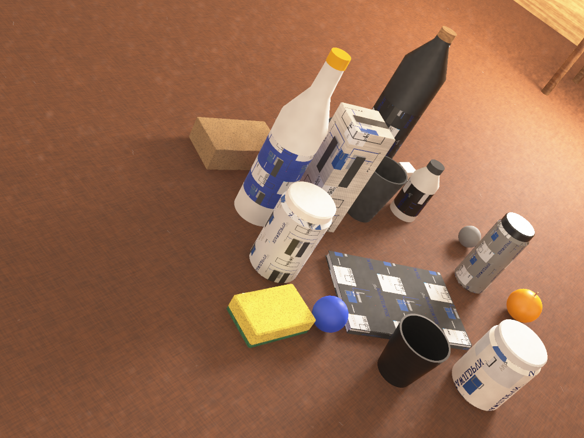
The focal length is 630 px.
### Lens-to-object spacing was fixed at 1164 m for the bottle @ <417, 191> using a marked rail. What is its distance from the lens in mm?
About 1164 mm, going by the photo. Is 1164 m a typo?

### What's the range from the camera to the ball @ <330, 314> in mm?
approximately 868 mm

